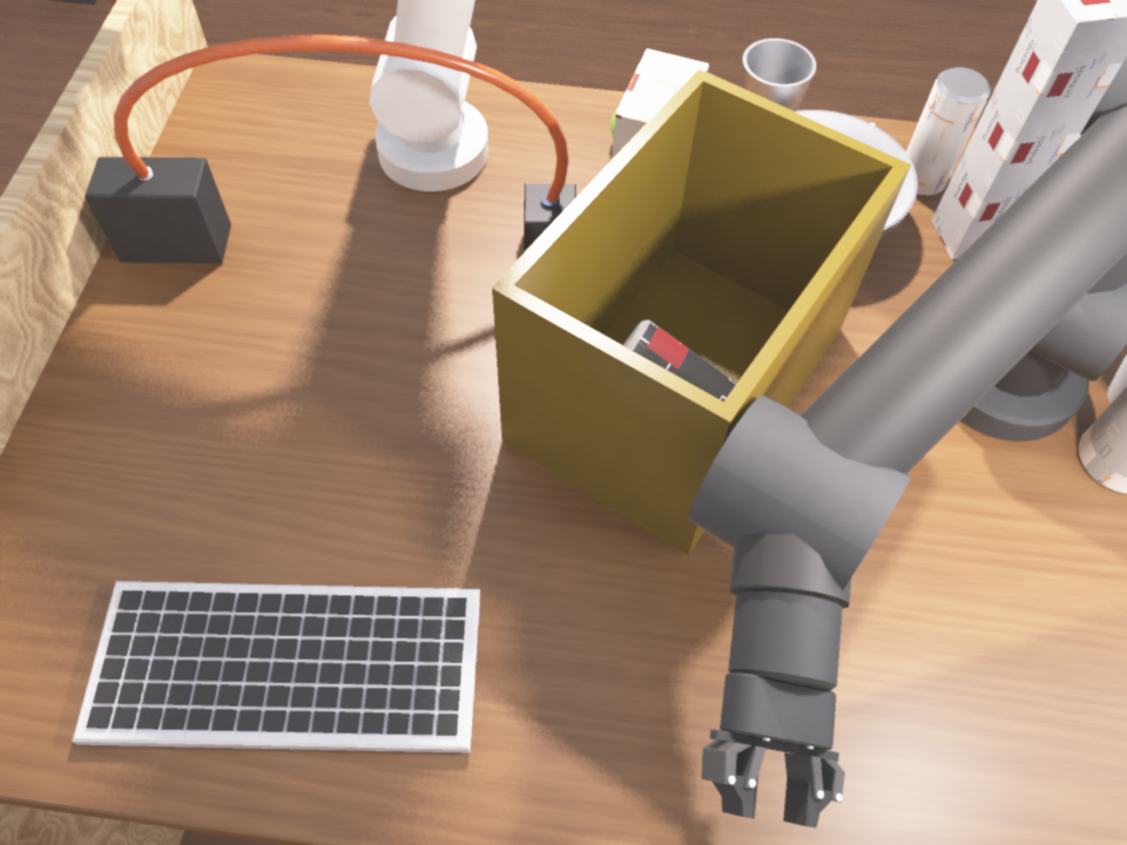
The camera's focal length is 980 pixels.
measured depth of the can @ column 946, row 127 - 99.8cm
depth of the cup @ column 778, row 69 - 110.4cm
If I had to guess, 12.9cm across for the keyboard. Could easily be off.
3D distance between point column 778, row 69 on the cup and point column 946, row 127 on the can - 20.6cm
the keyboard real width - 13.1cm
